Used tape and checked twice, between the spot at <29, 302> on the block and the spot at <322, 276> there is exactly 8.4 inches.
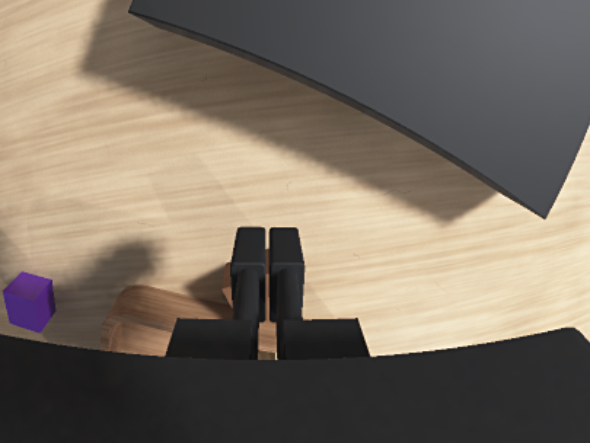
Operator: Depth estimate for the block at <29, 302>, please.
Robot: 7.8 inches
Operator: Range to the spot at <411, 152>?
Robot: 8.6 inches
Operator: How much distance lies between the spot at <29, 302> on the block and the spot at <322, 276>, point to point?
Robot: 8.4 inches
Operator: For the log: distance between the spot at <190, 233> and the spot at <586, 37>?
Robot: 11.3 inches
